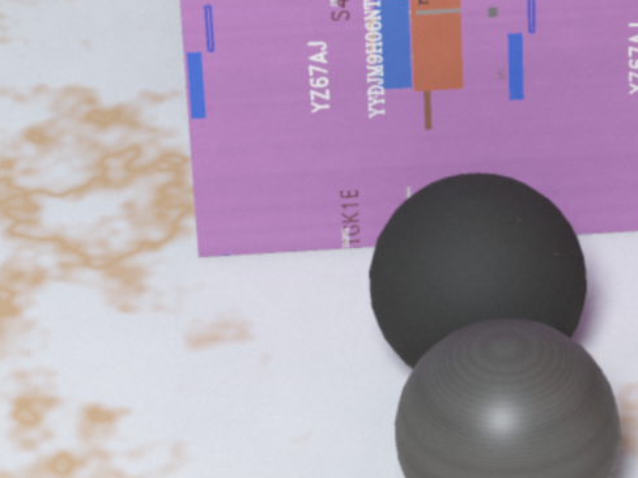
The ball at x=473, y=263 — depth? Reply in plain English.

950 mm.

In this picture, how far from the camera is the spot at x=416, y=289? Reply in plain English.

953 mm or so.

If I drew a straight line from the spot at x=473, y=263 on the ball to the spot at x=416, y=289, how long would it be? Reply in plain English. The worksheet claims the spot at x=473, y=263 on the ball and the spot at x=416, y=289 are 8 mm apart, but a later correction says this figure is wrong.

Around 12 mm, point to point.

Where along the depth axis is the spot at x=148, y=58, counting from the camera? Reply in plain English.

That's 1059 mm.

